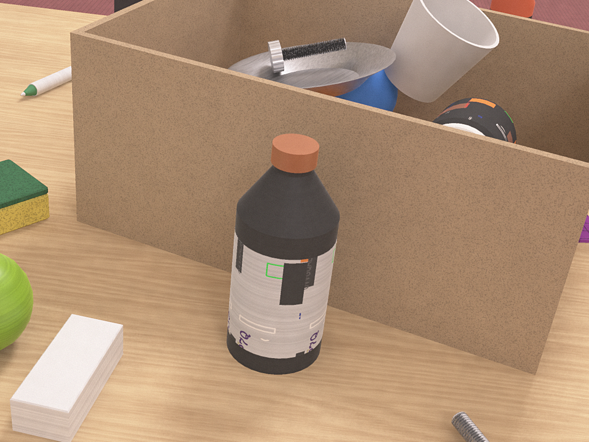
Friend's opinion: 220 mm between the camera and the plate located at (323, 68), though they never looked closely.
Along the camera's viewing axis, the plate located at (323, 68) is 799 mm out.
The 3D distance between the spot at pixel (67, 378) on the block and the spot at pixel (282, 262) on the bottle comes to 153 mm.
